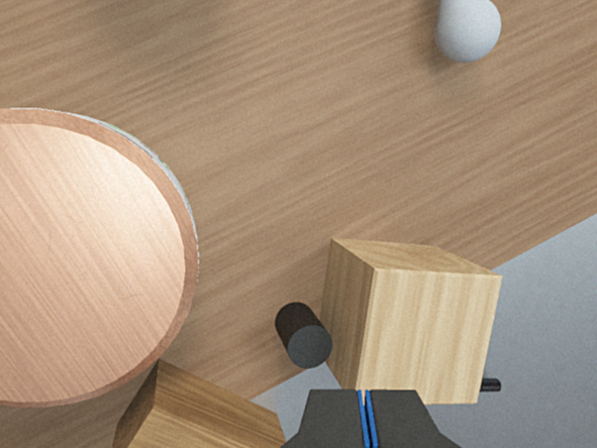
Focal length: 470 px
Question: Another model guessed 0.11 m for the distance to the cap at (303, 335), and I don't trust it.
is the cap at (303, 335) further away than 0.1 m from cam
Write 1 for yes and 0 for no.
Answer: 1

